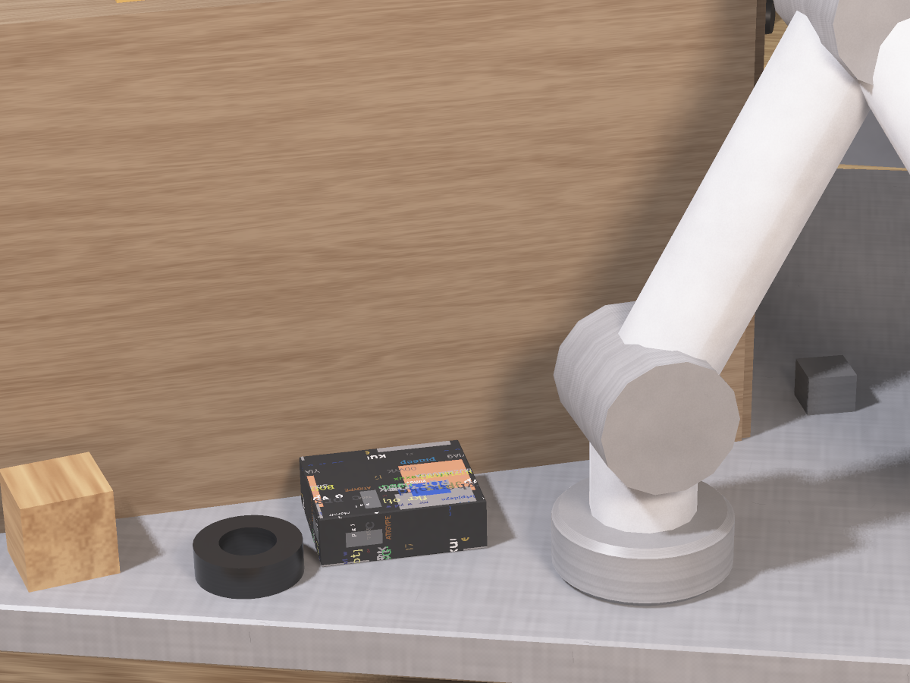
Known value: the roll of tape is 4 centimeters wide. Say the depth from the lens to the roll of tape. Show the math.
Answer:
Actual size = 4.0 cm (as stated)
Opposite edges: (193, 559), (303, 554)
Apparent size = √((303 − 193)² + (559 − 554)²) = 110 px
Focal length ≈ 2400 px
Depth = focal length × actual size / apparent size = 2400 × 4.0 / 110 = 87.3 cm
